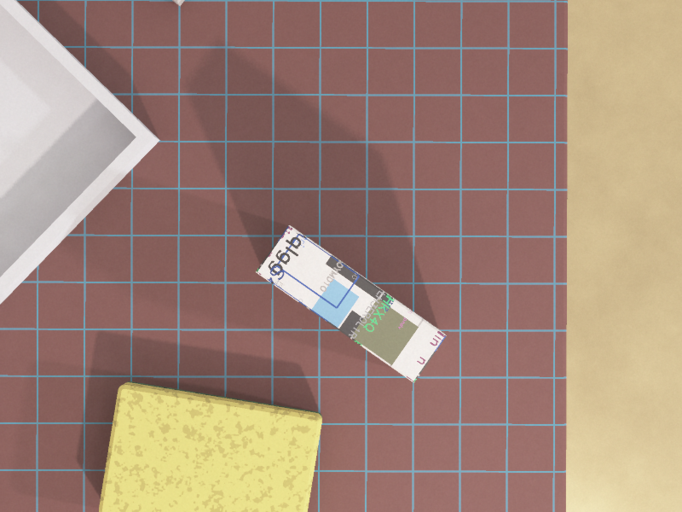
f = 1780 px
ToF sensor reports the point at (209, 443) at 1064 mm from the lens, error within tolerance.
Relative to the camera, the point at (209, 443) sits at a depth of 1064 mm.
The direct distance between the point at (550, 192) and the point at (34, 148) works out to 318 mm.
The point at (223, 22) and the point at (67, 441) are 275 mm apart.
